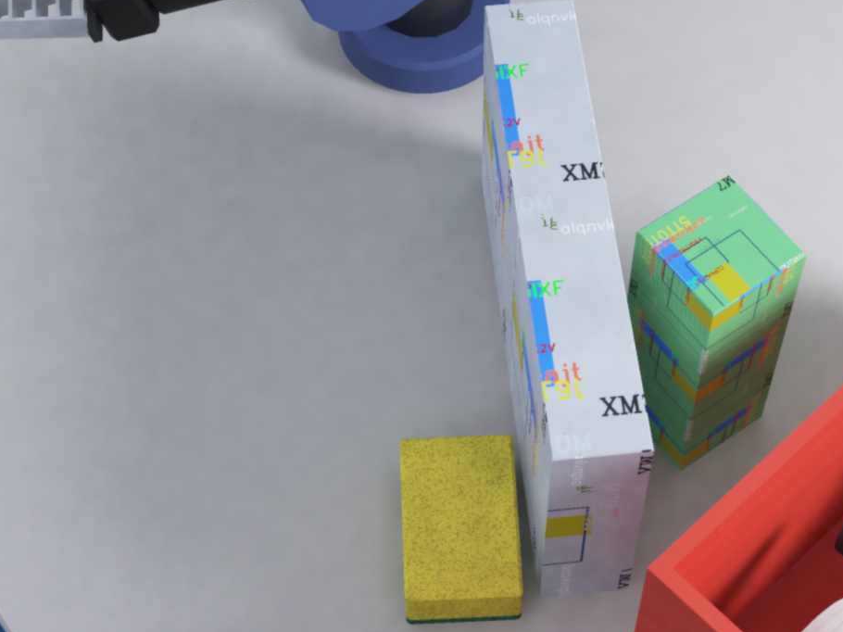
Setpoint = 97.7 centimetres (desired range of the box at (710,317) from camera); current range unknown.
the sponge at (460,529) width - 7 centimetres
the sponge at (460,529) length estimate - 11.5 centimetres
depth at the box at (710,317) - 107.9 centimetres
